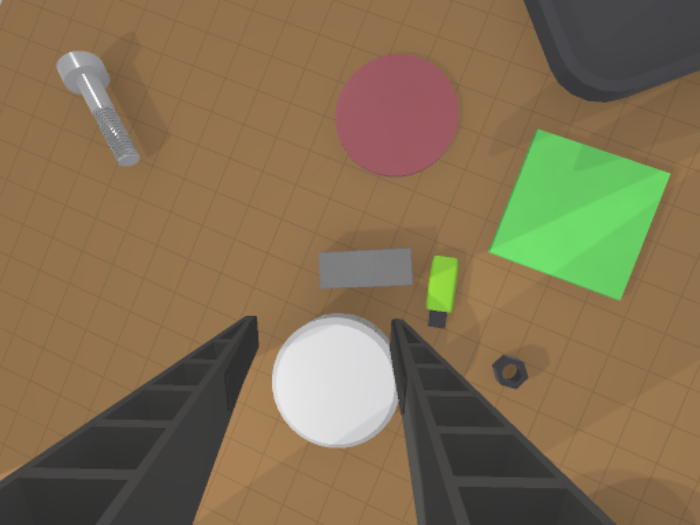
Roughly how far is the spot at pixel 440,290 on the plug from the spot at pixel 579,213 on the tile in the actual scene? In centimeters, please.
10.8 centimeters.

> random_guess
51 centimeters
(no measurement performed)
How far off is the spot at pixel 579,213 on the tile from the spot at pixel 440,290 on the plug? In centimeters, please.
10.8 centimeters.

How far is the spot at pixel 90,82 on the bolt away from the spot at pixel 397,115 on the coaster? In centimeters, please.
22.6 centimeters.

